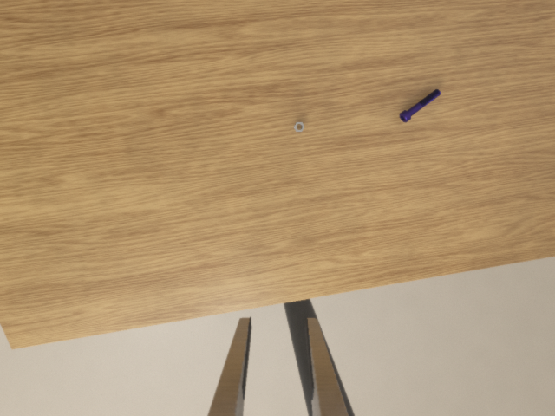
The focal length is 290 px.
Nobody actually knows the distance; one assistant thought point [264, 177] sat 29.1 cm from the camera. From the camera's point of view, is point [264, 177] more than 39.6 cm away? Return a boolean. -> false
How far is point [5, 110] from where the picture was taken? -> Depth: 28.1 cm.
